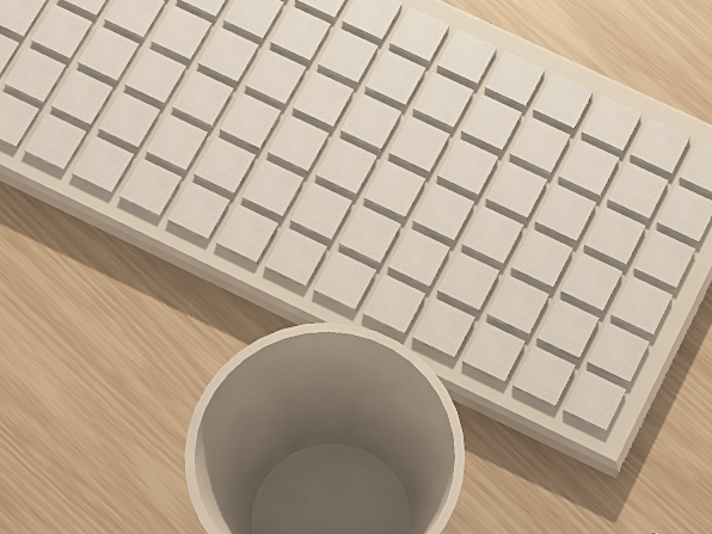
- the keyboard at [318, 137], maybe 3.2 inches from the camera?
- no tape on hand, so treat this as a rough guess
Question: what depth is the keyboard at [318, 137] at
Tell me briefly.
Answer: 32.5 inches, roughly.

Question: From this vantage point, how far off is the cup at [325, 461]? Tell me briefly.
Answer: It's about 31.4 inches away.

